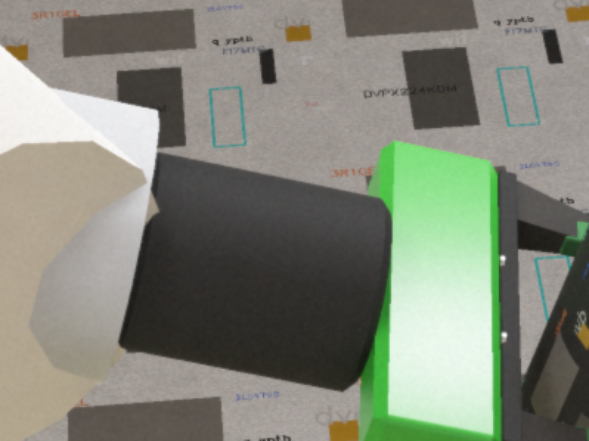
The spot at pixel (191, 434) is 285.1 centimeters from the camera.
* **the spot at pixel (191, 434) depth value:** 285.1 centimeters
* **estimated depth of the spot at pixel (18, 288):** 103.9 centimeters
